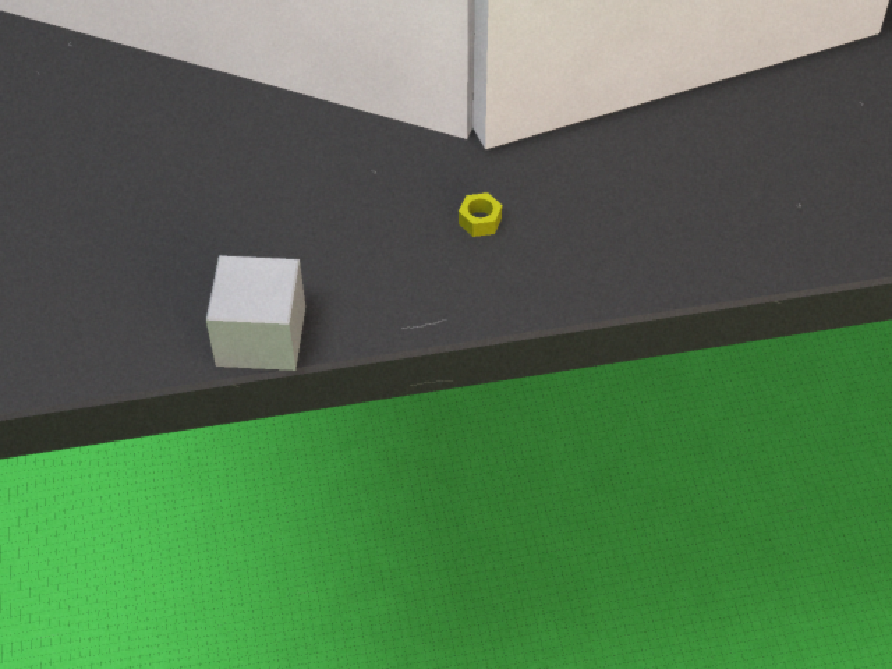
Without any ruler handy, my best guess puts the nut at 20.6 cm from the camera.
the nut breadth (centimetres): 1.7
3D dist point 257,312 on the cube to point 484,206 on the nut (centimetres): 12
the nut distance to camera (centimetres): 64.7
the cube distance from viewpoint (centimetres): 57.9
